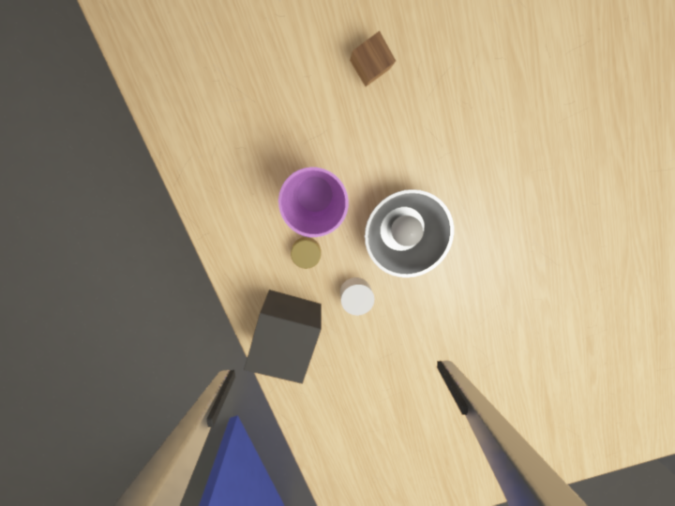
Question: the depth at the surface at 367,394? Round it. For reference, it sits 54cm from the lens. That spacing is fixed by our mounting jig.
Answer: Using the given value, 54cm.

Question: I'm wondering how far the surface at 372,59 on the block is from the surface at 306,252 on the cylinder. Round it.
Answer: It comes to 25cm.

